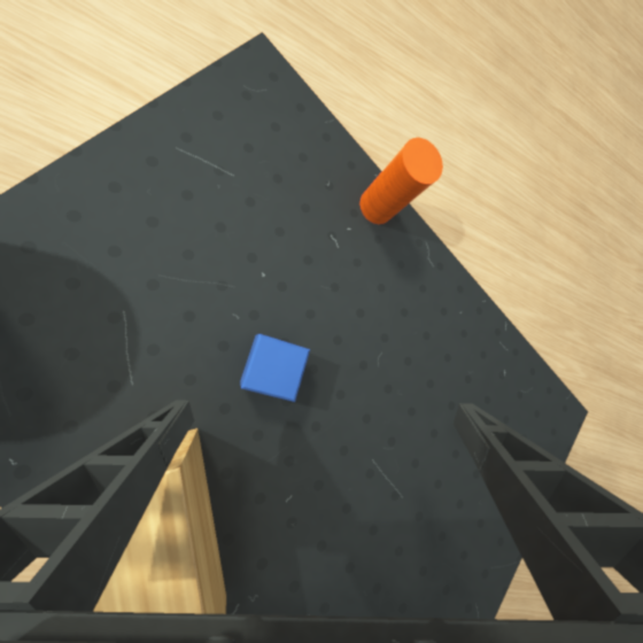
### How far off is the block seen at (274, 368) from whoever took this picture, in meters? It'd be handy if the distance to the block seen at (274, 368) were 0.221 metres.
0.149 metres

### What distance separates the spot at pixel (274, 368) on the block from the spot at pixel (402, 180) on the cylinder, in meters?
0.137 metres

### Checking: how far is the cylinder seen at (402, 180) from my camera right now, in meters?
0.163 metres

